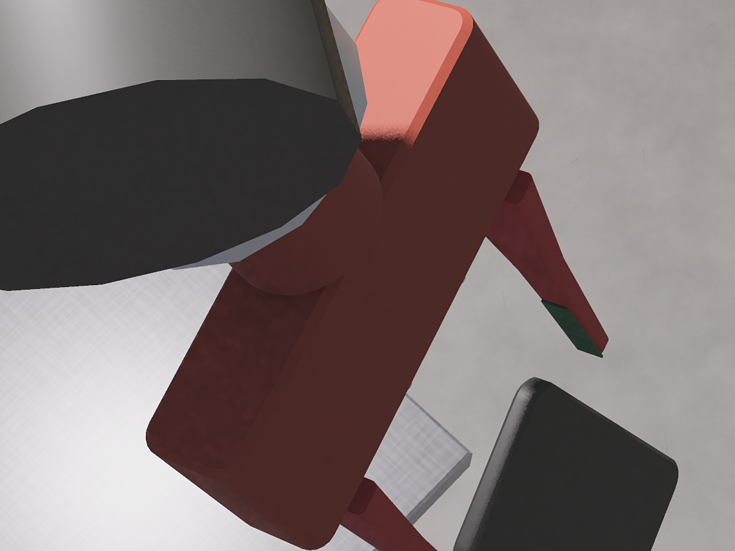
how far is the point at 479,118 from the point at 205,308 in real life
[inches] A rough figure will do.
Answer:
22
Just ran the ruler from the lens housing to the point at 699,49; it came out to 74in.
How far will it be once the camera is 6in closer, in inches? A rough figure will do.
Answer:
68
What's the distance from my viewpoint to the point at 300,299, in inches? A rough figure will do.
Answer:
21
